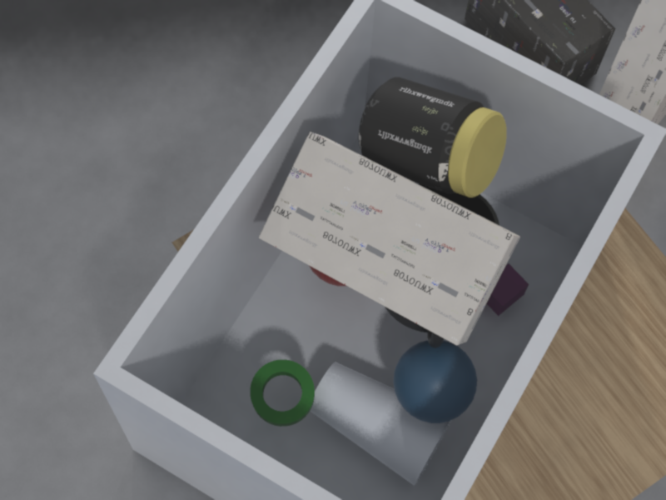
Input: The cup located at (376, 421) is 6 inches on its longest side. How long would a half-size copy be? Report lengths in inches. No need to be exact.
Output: 3 inches
